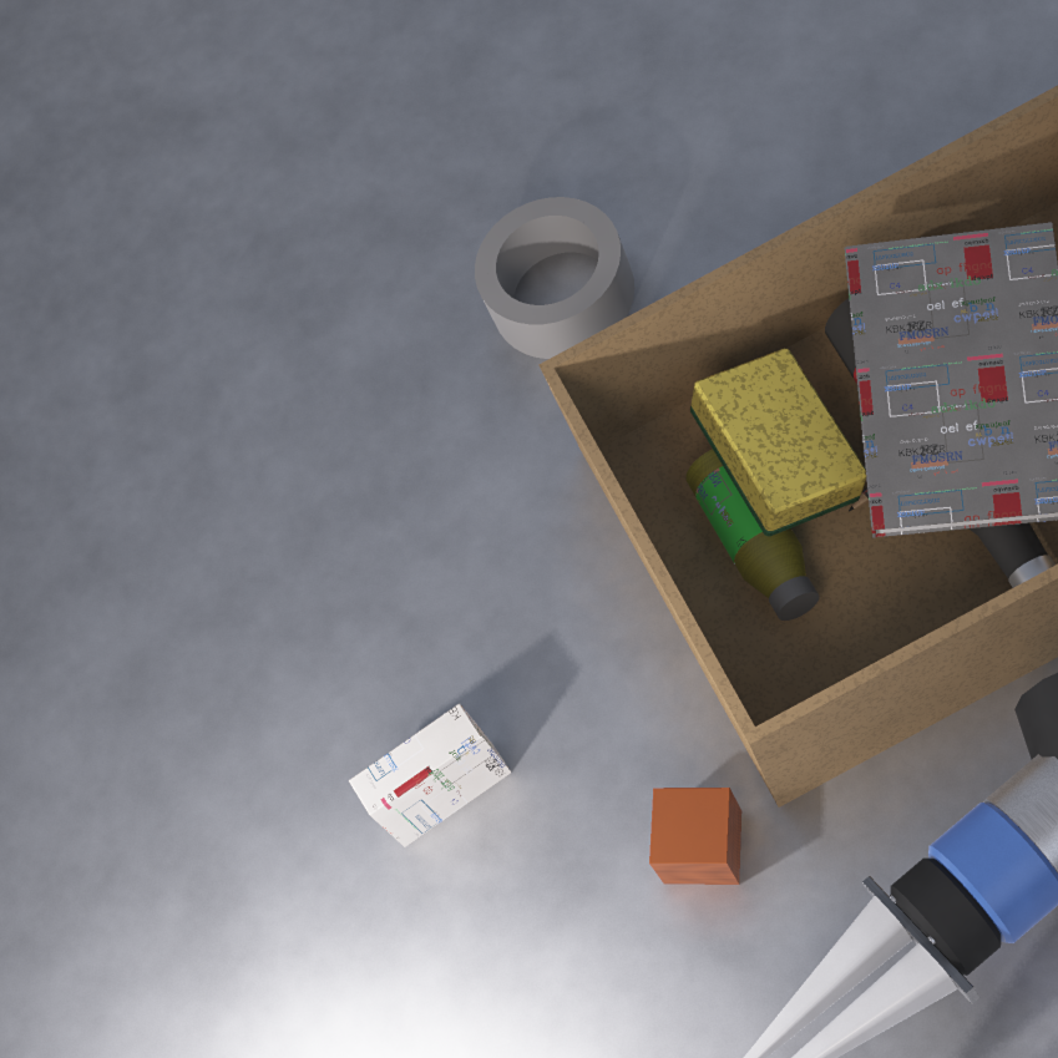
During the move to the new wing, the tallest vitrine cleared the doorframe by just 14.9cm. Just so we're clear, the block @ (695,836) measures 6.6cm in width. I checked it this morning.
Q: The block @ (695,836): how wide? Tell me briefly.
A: According to the information above, 6.6cm.
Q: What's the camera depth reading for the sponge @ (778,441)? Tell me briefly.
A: That's 149.1cm.
